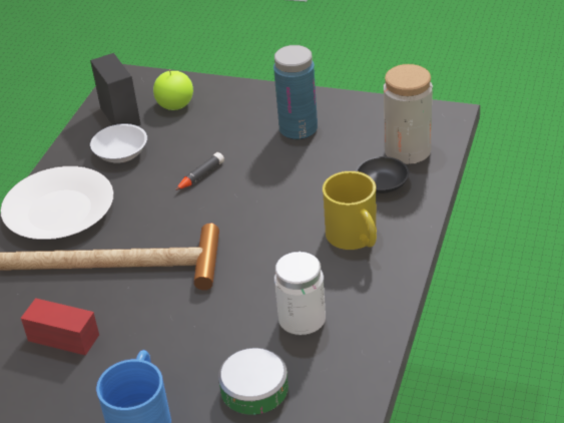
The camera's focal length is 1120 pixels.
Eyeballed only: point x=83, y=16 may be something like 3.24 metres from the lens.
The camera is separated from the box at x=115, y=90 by 1.79 metres.
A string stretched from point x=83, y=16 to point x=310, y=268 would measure 2.28 metres.
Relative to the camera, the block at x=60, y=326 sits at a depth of 1.45 metres.
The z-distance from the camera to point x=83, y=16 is 3.5 metres.
